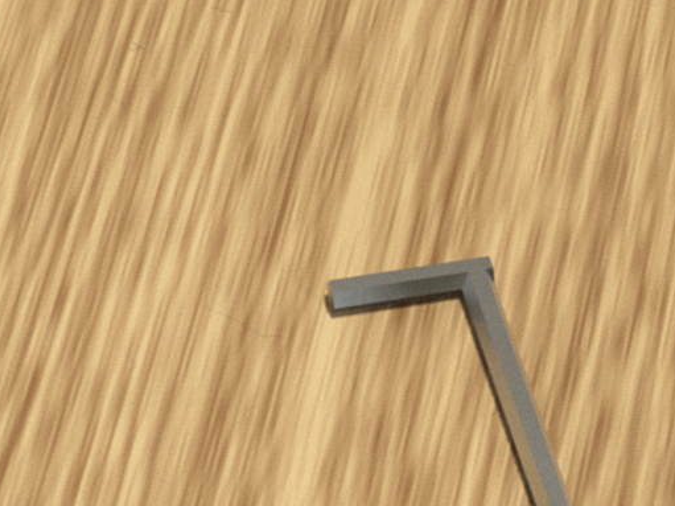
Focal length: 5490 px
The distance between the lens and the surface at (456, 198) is 0.949 m.
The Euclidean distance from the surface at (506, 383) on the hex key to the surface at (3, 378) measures 0.084 m.
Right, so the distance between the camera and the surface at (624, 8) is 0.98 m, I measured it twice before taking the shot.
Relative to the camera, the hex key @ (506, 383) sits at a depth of 0.908 m.
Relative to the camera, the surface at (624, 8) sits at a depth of 0.98 m.
